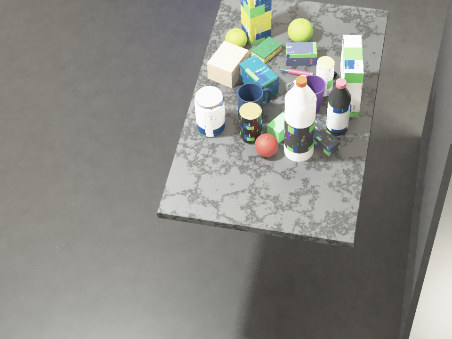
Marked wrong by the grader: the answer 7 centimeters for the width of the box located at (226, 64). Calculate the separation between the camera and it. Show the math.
True size ~ 9.5 cm
Edge pixels: (211, 56), (238, 68)
Size in pixels = sqrt((238 - 211)**2 + (68 - 56)**2) = 30 px
Focal length ~ 940 px
Depth = focal length * true size / size in pixels = 940 * 9.5 / 30 = 297.7 cm
